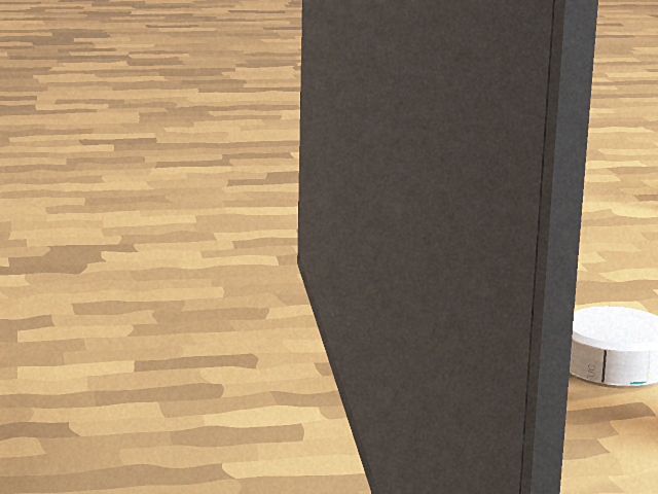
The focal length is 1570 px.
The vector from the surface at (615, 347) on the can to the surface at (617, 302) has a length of 19 centimeters.
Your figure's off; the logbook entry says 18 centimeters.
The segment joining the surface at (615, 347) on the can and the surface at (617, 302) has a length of 18 centimeters.
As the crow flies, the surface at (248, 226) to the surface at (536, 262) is 103 centimeters.
